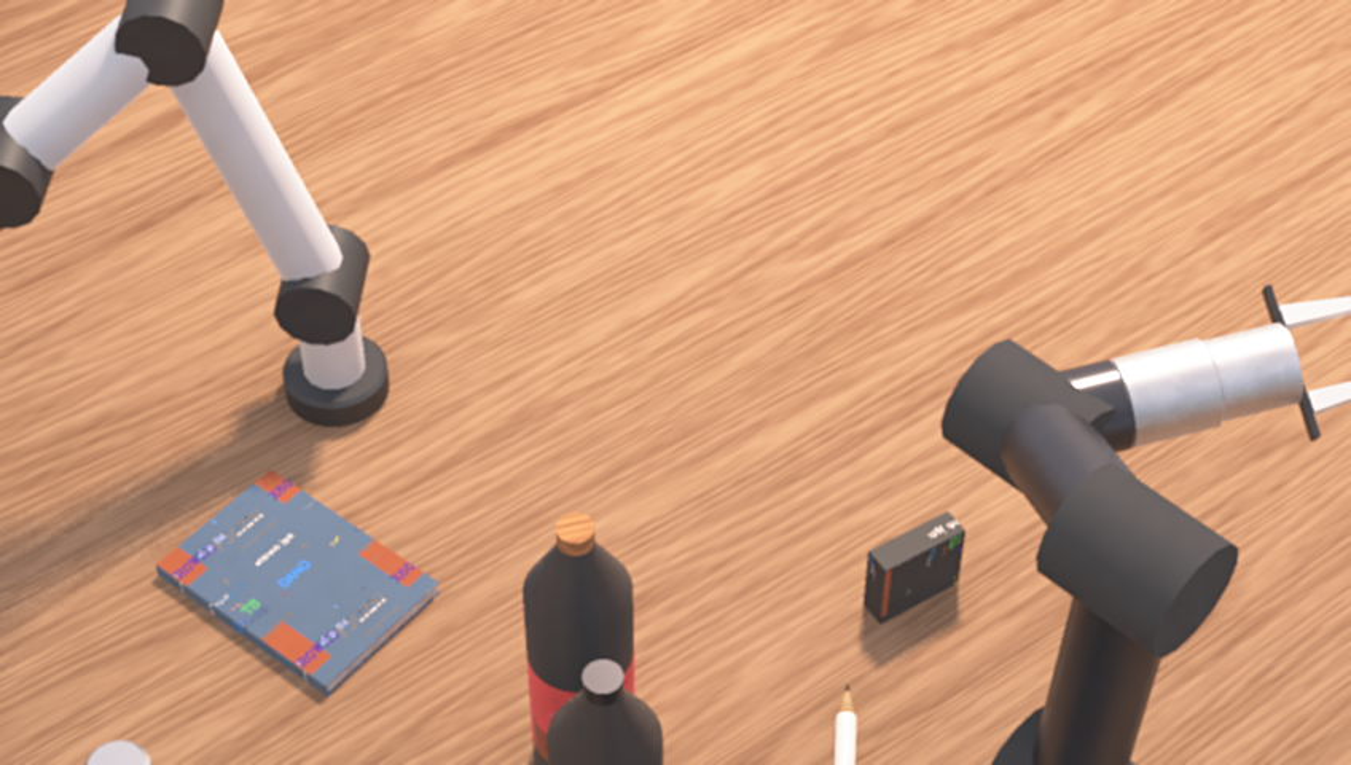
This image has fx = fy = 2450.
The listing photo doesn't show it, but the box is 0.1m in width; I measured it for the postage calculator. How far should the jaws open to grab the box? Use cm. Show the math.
Actual size = 10.0 cm, as given
There's nothing to calculate: the width is 10.0 cm.
